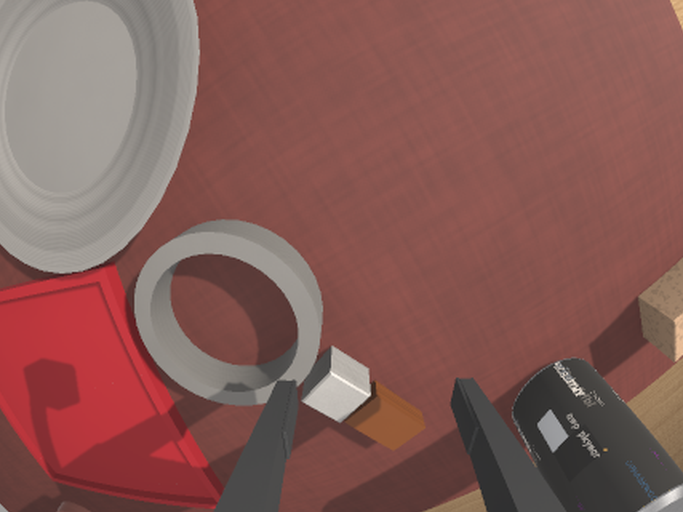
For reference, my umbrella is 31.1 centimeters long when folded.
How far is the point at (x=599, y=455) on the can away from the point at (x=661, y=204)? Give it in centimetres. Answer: 15.6 centimeters
